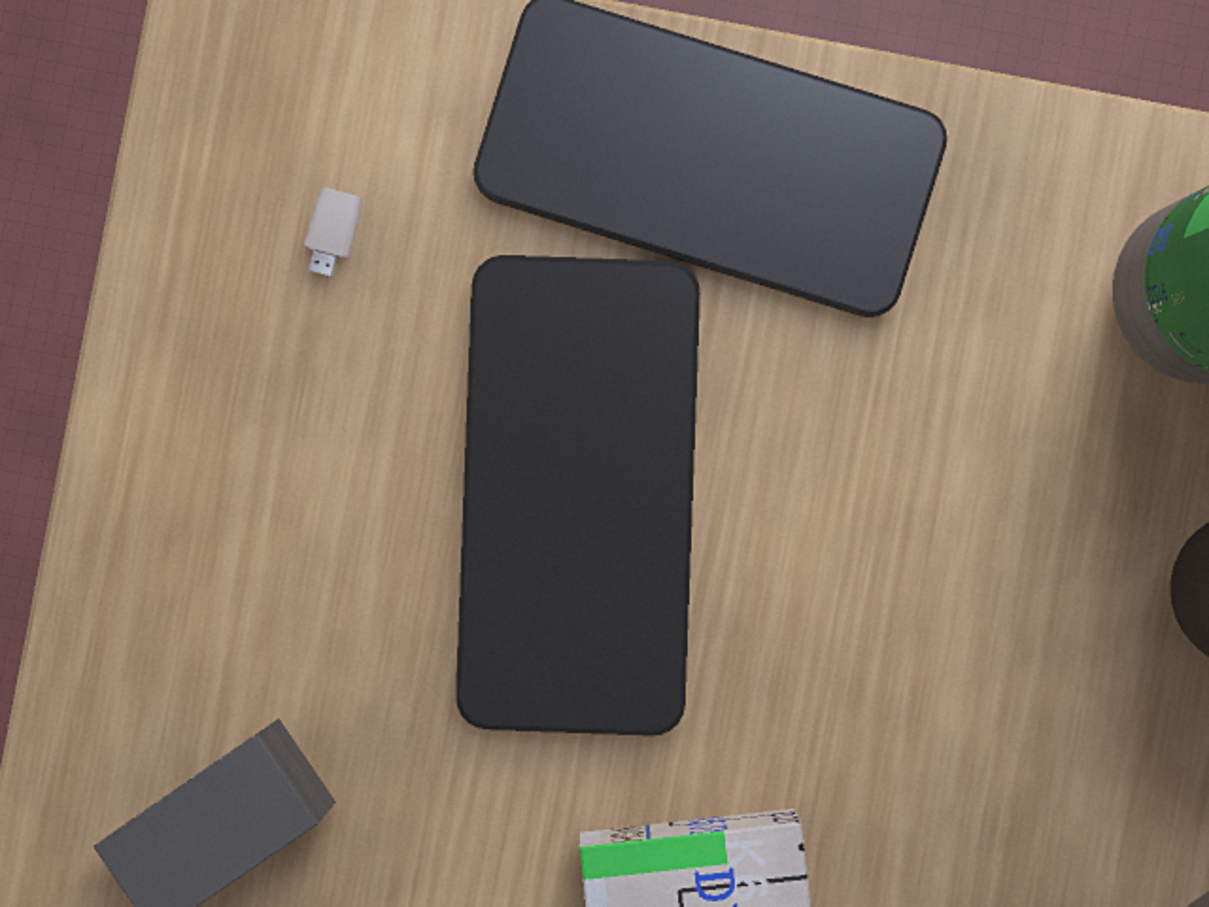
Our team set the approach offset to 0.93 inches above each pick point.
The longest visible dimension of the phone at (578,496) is 6 inches.
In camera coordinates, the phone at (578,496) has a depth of 26 inches.
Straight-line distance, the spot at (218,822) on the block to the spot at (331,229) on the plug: 7 inches.
